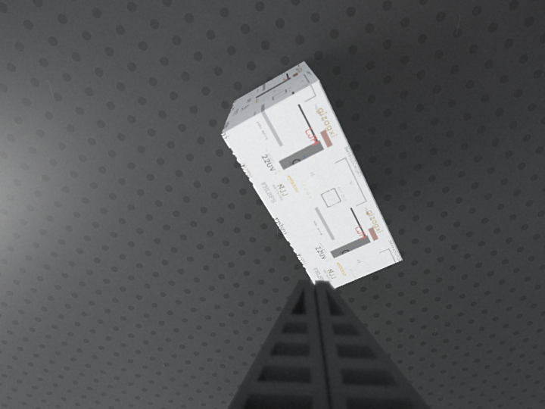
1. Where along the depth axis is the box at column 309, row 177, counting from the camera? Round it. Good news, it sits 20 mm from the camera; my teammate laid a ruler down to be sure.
I think there's been a mix-up: it looks like 20cm, not 20 mm.
